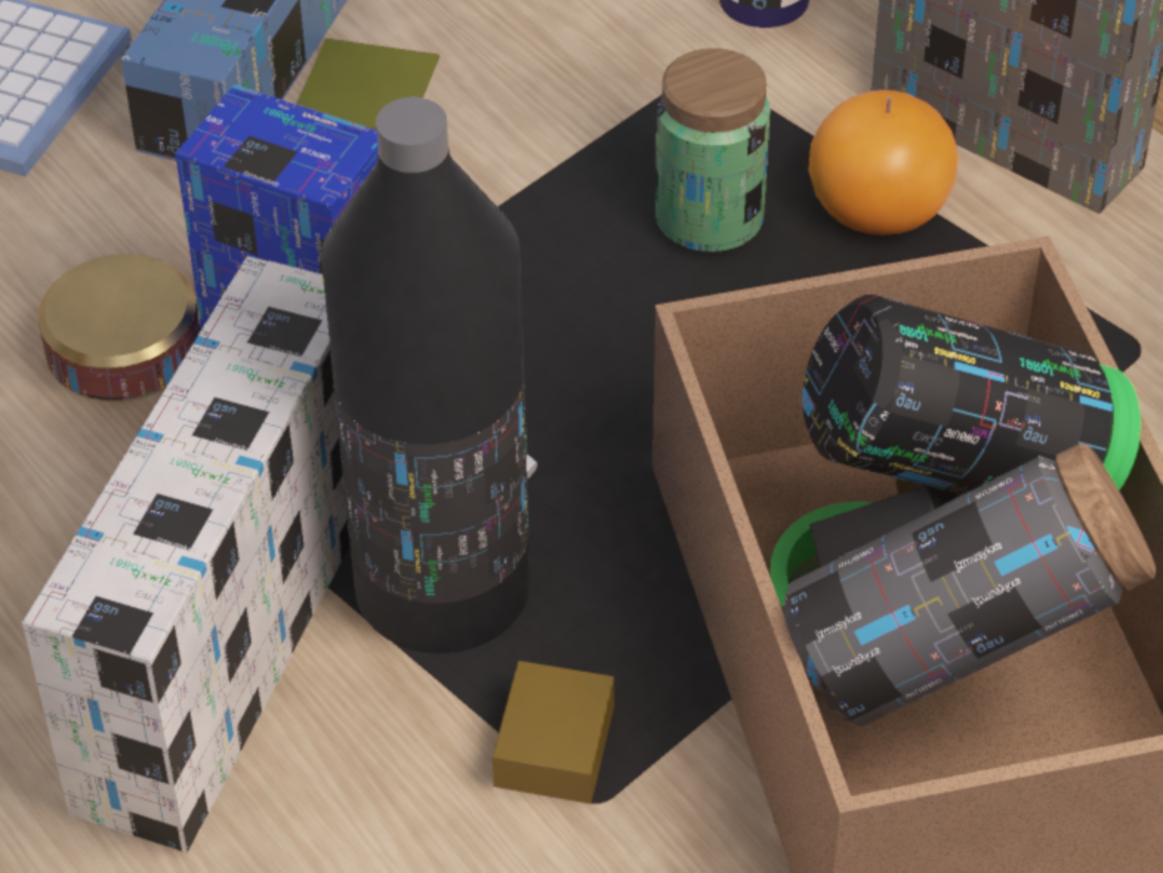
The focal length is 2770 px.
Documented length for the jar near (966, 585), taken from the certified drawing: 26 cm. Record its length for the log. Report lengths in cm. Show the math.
Actual span ≈ 26.0 cm (as stated)
No estimate is needed, so the answer is 26.0 cm.
